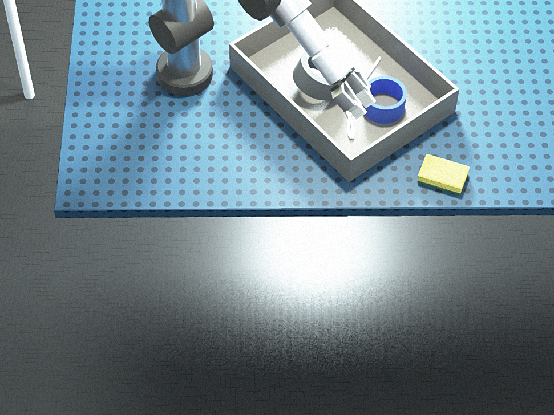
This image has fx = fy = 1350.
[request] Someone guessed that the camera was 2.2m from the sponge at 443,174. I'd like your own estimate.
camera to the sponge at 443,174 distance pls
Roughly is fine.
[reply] 2.8m
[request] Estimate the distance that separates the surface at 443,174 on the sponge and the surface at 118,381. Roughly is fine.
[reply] 1m
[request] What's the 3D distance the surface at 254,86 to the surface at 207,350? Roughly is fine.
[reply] 0.7m
